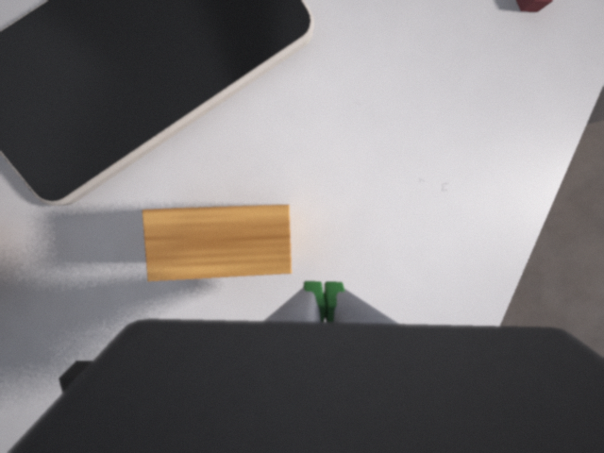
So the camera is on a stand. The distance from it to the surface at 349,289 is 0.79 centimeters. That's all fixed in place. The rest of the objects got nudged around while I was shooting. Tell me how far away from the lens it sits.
It looks closer to 15.5 centimeters, so I'd double-check that 0.79 centimeters.
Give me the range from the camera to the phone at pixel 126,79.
I'd estimate 12.9 centimeters.
